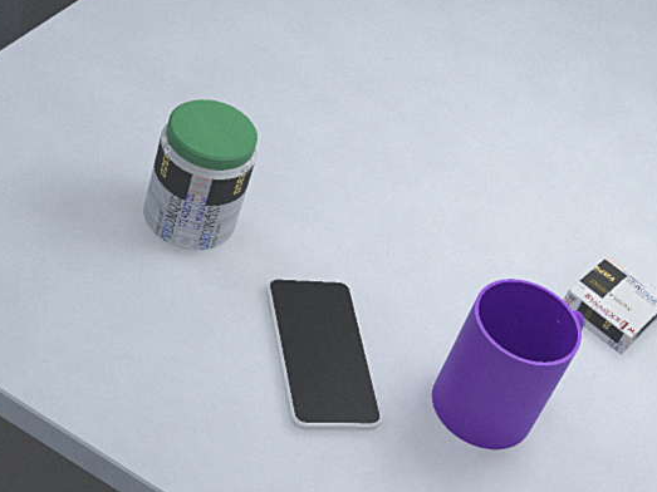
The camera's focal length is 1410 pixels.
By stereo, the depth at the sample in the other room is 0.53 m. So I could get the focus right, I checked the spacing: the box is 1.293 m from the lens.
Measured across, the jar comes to 0.076 m.
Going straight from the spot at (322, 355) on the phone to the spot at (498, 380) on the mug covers 0.155 m.
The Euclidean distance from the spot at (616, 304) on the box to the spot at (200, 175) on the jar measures 0.402 m.
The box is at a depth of 1.293 m.
